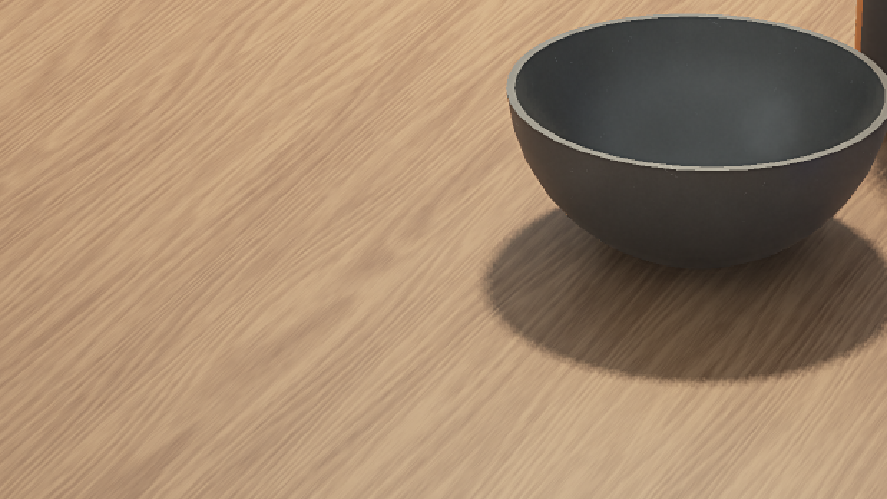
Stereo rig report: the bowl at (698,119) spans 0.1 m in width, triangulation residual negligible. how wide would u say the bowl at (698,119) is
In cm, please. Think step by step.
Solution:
True size = 10.0 cm (your figure)
No estimate is needed, so the answer is 10.0 cm.
